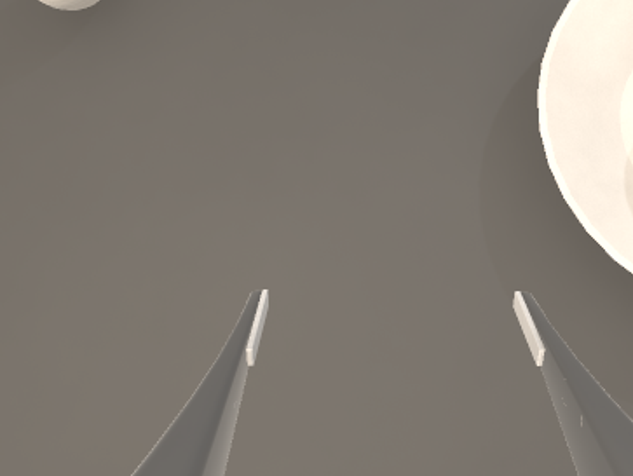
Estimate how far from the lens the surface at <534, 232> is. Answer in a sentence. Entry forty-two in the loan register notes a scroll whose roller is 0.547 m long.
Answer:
The distance between the lens and the surface at <534, 232> is 0.238 m.
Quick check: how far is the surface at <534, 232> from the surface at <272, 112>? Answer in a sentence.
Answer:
As the crow flies, the surface at <534, 232> to the surface at <272, 112> is 0.132 m.
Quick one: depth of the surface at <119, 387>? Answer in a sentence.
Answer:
Along the camera's viewing axis, the surface at <119, 387> is 0.269 m out.
